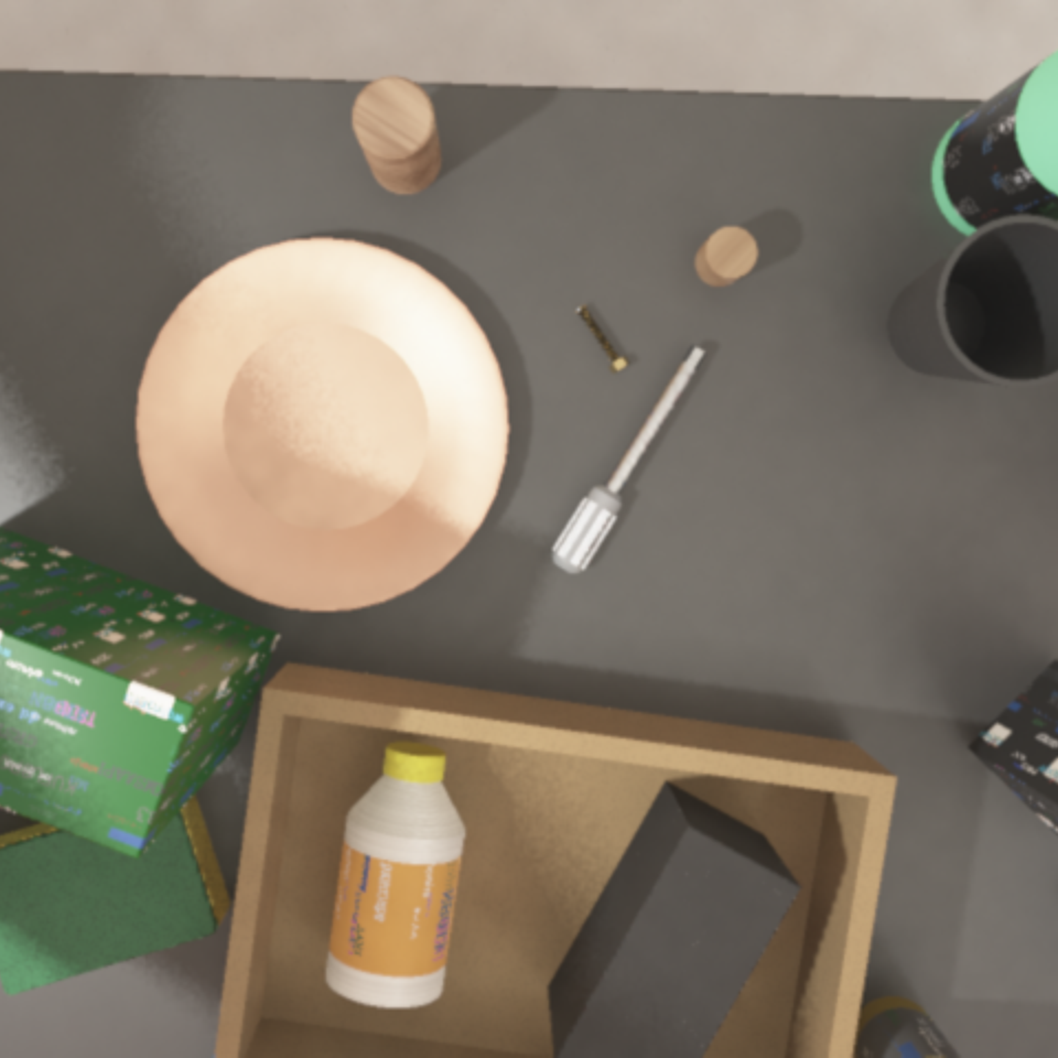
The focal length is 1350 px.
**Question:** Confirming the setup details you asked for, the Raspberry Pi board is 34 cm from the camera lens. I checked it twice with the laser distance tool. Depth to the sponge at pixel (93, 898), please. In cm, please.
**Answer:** About 67.4 cm

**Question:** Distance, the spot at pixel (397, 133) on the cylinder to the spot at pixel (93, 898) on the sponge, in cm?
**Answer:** About 40.1 cm

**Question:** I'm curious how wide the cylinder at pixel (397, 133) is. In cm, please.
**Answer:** About 3.5 cm

